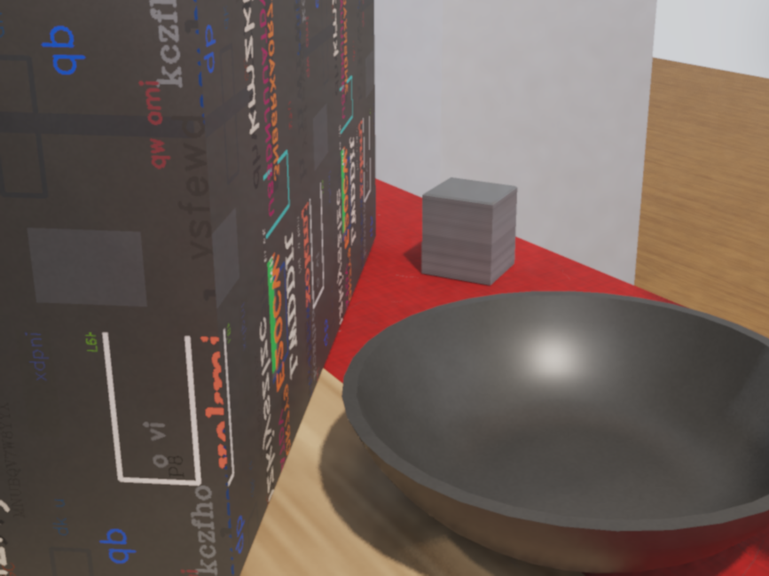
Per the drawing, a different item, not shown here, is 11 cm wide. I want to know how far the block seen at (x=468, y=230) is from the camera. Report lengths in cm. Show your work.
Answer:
Real span ≈ 3.2 cm
Edge pixels: (423, 229), (515, 233)
Span in pixels = √((515 − 423)² + (233 − 229)²) = 92 px
Focal length ≈ 1010 px
Distance from the camera = focal length × real span ÷ span in pixels = 1010 × 3.2 ÷ 92 = 35.1 cm
